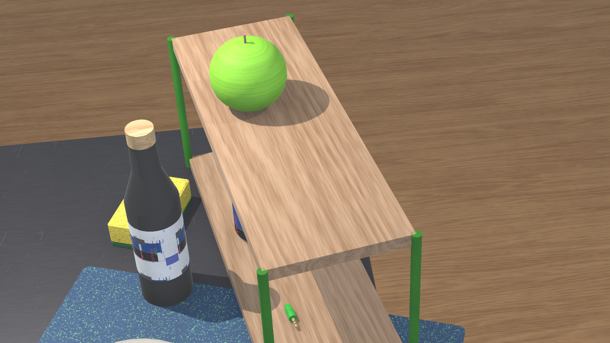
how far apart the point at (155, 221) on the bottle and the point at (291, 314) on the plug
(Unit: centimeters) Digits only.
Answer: 17.9
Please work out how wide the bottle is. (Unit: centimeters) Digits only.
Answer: 5.9
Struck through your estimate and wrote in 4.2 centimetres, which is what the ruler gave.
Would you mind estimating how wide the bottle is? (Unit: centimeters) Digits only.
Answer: 4.2
